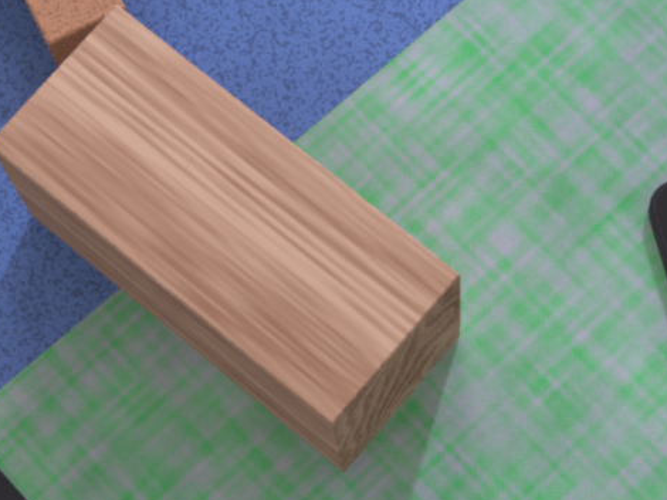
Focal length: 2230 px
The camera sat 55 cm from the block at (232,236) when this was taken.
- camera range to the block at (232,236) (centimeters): 55
